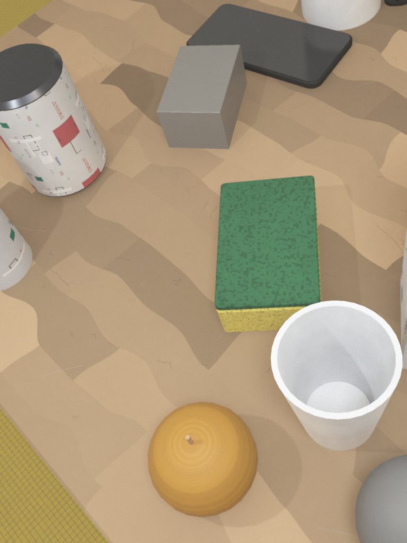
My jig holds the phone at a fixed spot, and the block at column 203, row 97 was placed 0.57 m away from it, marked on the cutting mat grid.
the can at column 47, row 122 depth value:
0.526 m.
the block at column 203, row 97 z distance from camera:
0.57 m.
